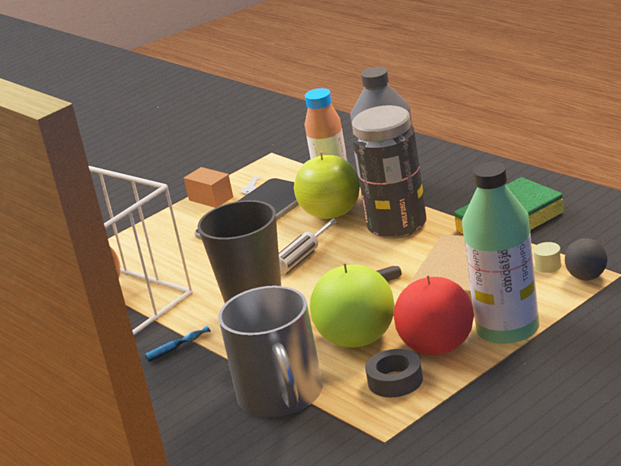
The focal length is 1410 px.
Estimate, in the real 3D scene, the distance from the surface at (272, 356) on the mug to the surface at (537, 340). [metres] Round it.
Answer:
0.3 m
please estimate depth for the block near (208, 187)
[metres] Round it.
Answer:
1.7 m
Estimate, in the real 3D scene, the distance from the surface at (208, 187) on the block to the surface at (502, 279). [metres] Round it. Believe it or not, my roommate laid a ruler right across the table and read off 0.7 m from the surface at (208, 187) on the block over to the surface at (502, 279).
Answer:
0.7 m
